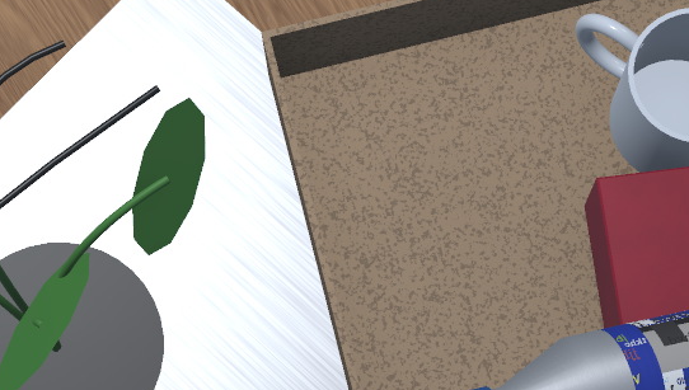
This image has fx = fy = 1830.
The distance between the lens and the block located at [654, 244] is 98.9 centimetres.
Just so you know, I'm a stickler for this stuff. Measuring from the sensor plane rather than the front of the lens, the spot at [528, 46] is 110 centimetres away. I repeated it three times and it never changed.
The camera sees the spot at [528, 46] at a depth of 110 centimetres.
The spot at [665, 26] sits 102.7 centimetres from the camera.
